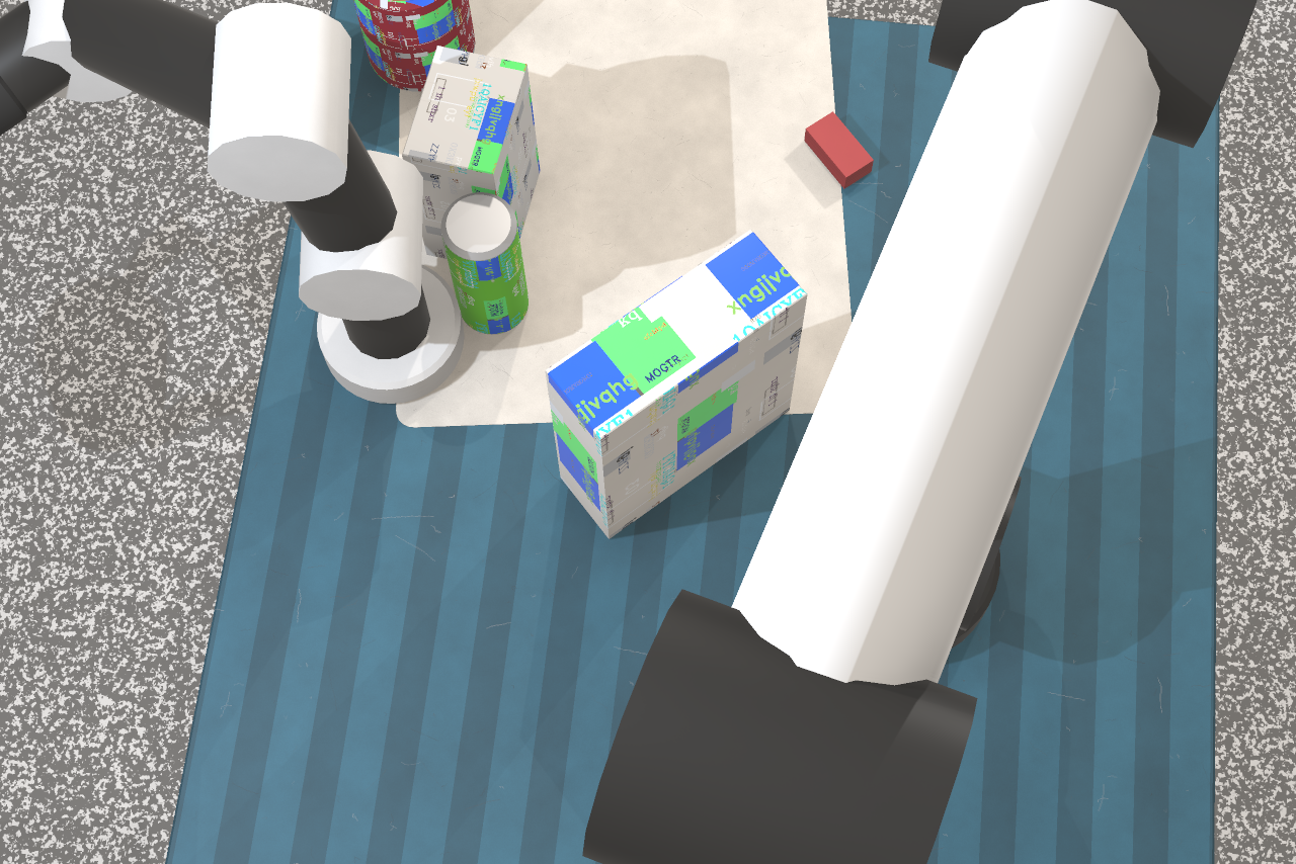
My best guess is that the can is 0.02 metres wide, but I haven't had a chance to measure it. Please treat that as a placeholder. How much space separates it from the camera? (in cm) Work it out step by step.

Real span ≈ 5.1 cm
Edges: (451, 271), (522, 255)
Span in the image = √((522 - 451)² + (271 - 255)²) = 73 px
Focal length ≈ 2000 px
Distance from the camera = focal length · real span / span in the image = 2000 · 5.1 / 73 = 139.7 cm
